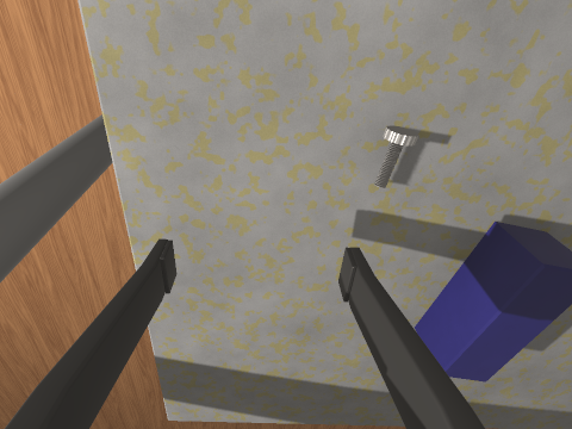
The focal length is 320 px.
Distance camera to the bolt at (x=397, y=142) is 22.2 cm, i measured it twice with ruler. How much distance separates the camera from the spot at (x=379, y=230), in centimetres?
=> ~28.8 cm.
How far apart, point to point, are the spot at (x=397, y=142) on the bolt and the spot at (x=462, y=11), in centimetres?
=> ~8.2 cm.
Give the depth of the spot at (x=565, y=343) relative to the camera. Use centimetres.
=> ~39.6 cm.
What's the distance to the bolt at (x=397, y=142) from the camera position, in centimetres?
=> 22.2 cm.
